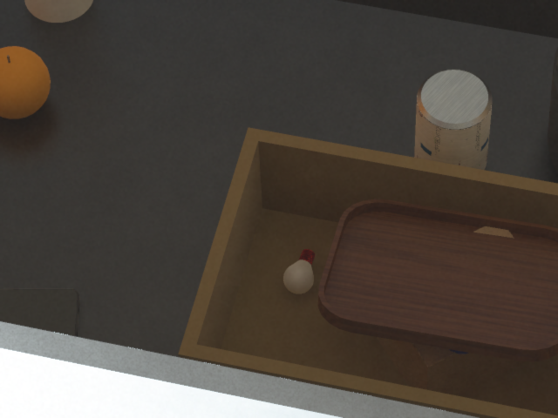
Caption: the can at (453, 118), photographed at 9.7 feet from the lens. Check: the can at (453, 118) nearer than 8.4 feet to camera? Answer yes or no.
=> no
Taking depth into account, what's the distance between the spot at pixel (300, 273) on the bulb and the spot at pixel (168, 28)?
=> about 1.7 feet
